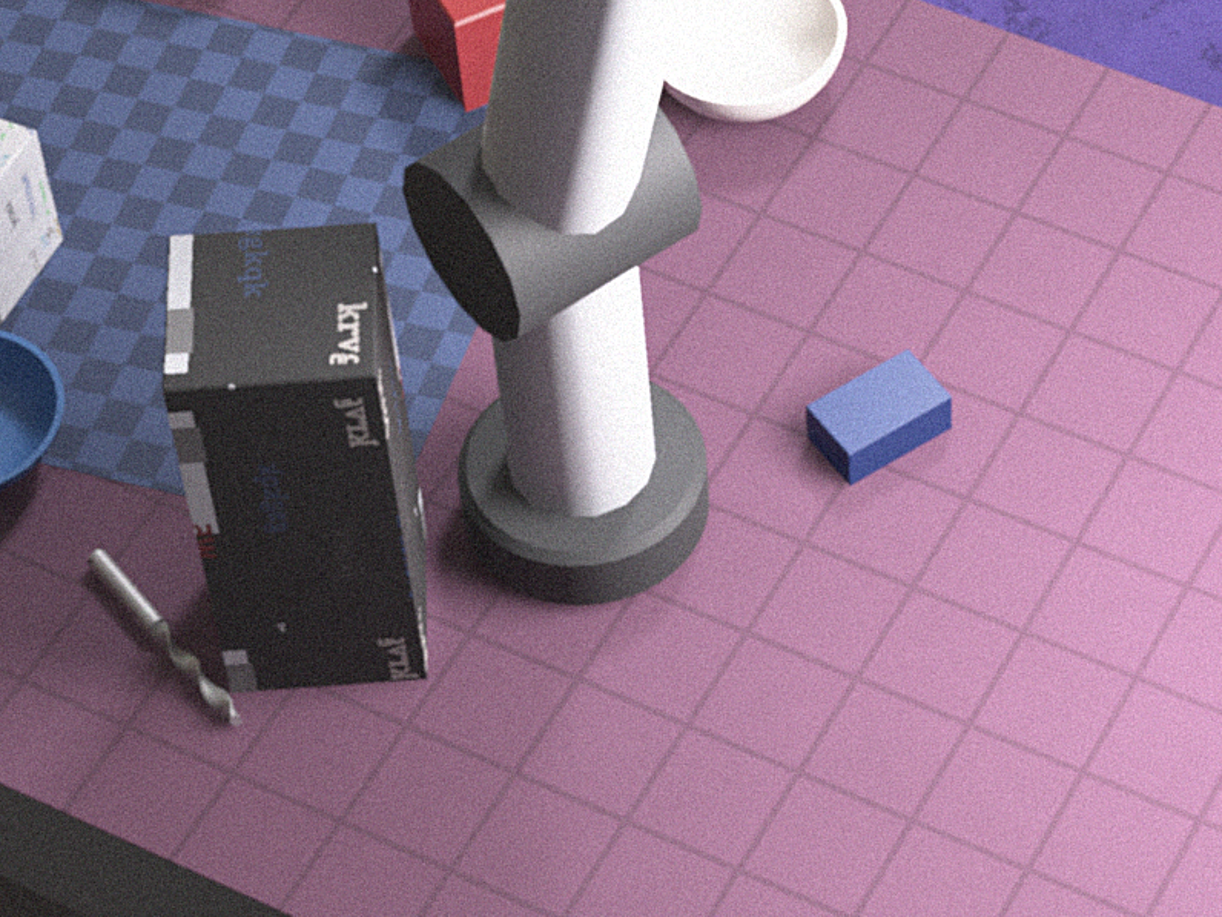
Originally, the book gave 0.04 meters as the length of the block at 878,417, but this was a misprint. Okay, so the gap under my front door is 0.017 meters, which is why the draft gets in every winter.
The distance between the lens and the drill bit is 1.7 meters.
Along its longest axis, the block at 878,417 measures 0.06 meters.
